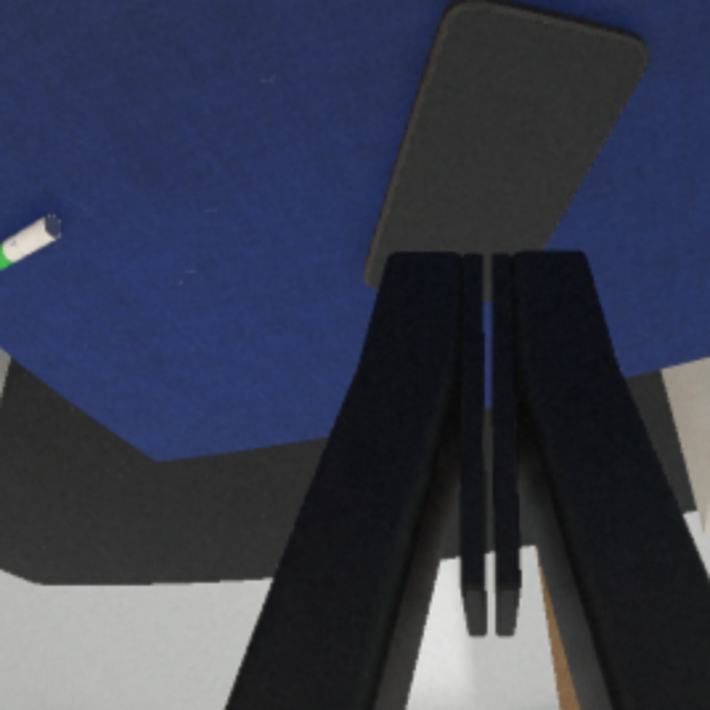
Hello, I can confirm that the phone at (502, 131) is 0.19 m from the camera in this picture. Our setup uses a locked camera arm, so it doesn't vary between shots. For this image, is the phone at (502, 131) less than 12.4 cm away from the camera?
no
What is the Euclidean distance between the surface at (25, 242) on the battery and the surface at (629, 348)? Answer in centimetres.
25.6
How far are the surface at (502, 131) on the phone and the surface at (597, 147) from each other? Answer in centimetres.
3
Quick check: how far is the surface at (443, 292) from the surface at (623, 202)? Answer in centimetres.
18.2
